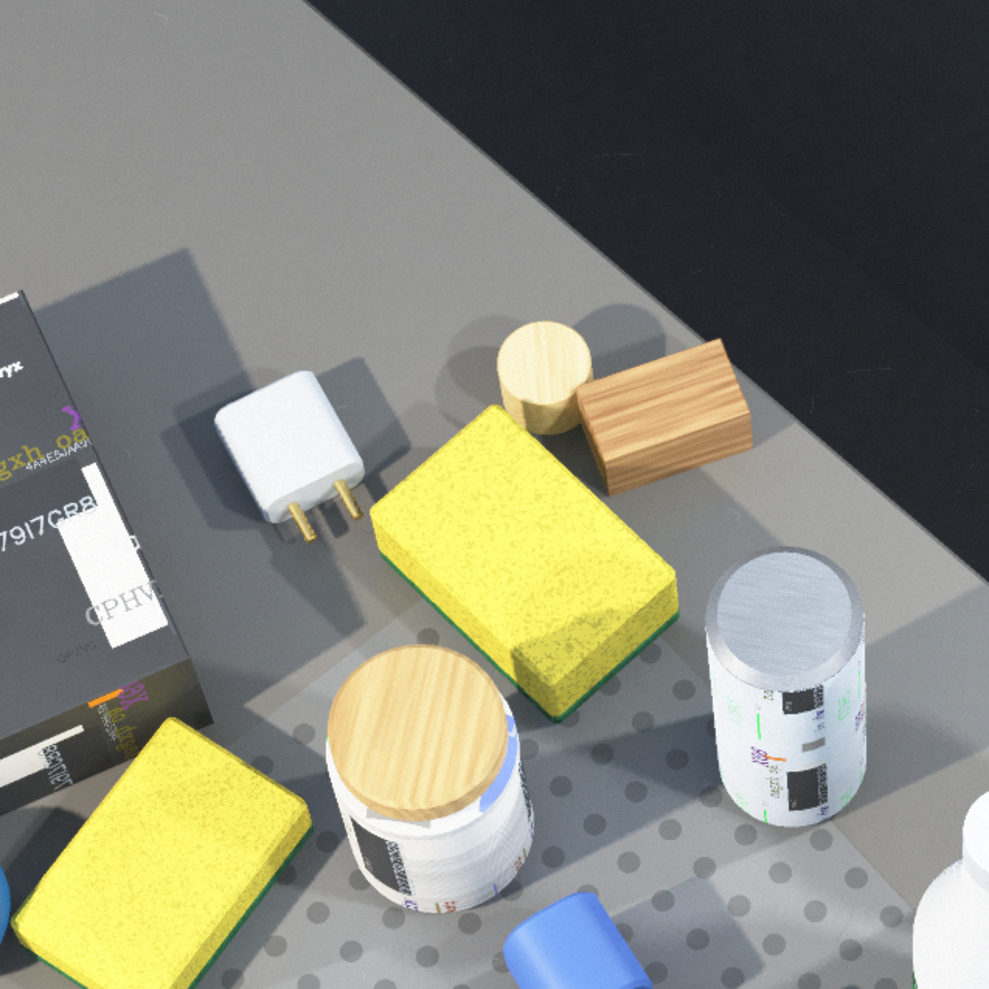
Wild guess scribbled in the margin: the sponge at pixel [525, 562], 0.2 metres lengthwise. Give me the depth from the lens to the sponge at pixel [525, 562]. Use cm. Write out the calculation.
Real size ≈ 10.4 cm
Edge pixels: (424, 463), (629, 662)
Size in the image = sqrt((629 - 424)^2 + (662 - 463)^2) = 286 px
Focal length ≈ 4600 px
Depth = focal length * real size / size in the image = 4600 * 10.4 / 286 = 167.3 cm
